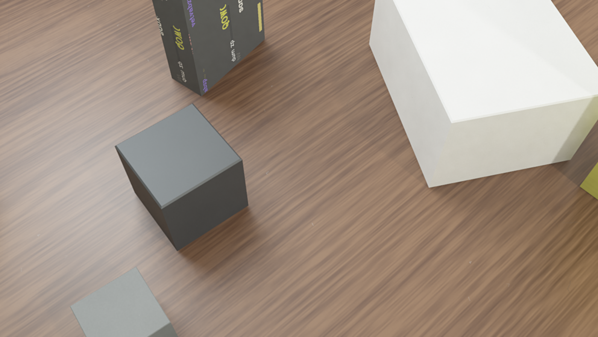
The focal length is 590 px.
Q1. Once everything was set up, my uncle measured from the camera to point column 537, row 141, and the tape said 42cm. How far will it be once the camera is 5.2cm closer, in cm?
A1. 36.8

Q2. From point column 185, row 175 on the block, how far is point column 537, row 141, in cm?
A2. 24.9

